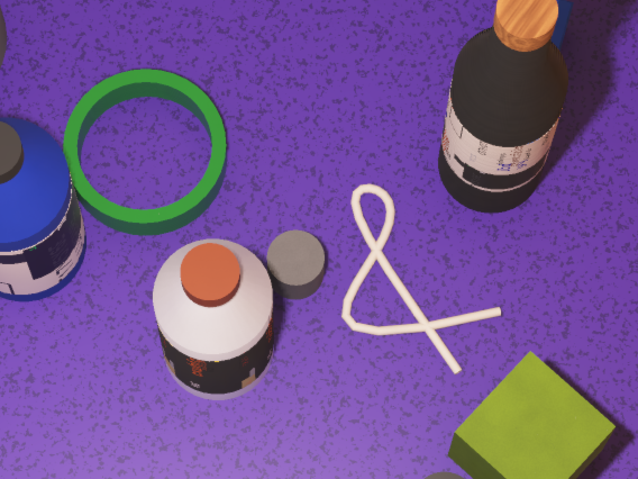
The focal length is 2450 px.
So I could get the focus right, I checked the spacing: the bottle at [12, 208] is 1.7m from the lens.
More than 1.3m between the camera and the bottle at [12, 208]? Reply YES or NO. YES.
